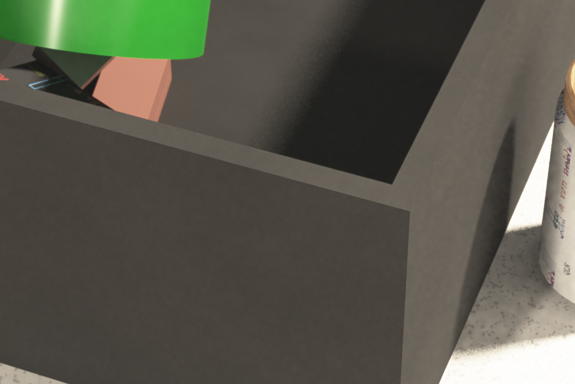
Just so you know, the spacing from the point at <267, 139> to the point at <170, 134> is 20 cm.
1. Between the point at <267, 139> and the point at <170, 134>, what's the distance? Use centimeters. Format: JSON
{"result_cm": 20}
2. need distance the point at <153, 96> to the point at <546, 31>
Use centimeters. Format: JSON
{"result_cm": 17.1}
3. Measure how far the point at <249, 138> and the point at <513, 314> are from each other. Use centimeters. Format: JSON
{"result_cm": 14.2}
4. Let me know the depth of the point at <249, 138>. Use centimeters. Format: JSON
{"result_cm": 82.3}
